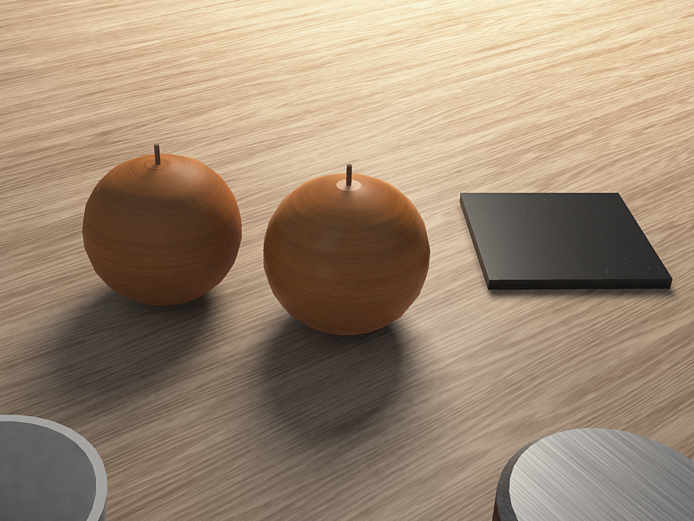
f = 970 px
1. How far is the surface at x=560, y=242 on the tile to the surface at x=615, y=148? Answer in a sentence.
The distance from the surface at x=560, y=242 on the tile to the surface at x=615, y=148 is 15.8 cm.
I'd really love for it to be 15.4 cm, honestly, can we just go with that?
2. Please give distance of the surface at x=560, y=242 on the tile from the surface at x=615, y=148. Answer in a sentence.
As the crow flies, the surface at x=560, y=242 on the tile to the surface at x=615, y=148 is 15.8 cm.
